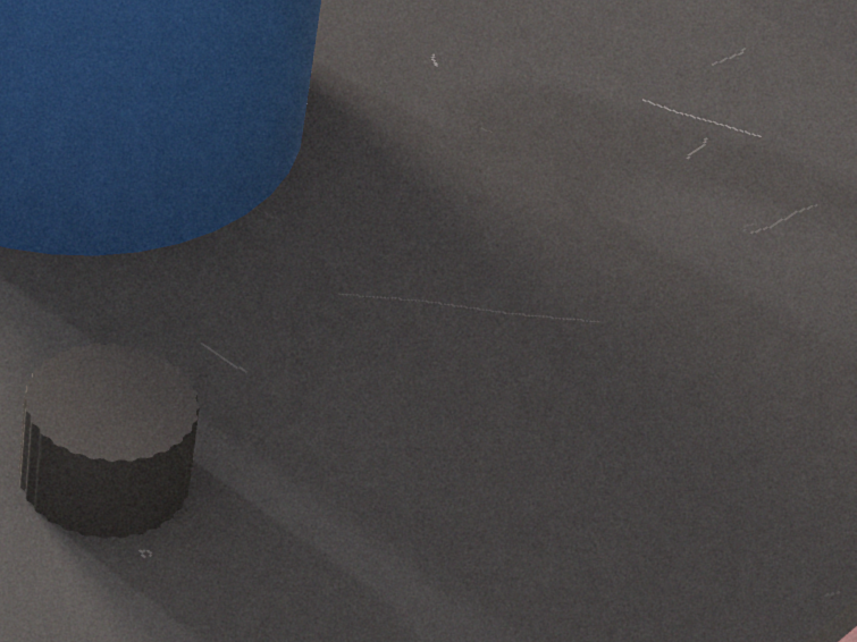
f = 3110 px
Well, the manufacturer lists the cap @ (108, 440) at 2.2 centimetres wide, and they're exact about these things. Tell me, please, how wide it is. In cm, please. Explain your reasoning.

Real span = 2.2 cm (as stated)
So the width is 2.2 cm.
